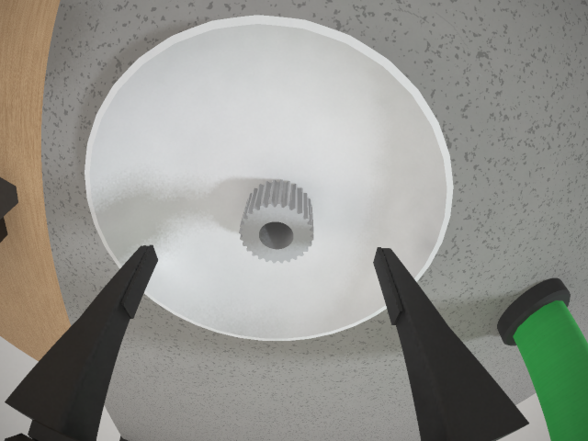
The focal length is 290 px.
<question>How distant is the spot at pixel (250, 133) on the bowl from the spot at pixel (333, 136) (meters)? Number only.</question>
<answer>0.039</answer>
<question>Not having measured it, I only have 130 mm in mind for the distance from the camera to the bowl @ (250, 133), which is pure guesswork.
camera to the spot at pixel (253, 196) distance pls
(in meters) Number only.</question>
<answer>0.138</answer>
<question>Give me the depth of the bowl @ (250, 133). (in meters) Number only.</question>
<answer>0.128</answer>
